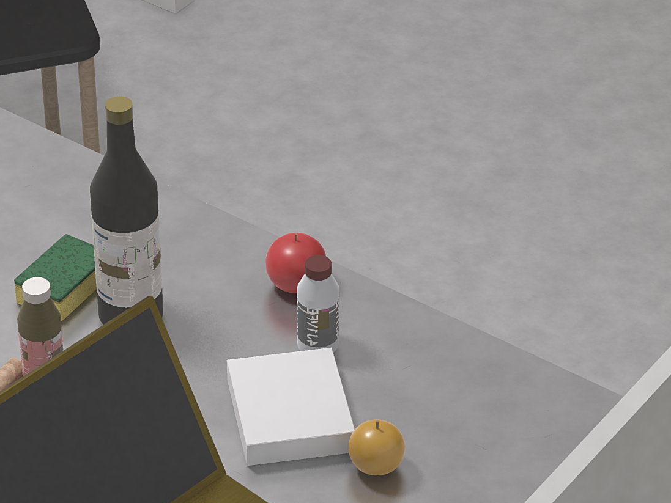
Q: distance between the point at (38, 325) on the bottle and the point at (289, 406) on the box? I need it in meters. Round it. 0.3
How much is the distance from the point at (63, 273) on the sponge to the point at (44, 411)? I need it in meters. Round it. 0.4
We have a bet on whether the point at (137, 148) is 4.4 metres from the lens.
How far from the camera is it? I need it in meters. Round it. 4.7
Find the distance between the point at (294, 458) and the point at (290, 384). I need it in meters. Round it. 0.1
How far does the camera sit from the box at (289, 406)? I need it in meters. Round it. 2.7
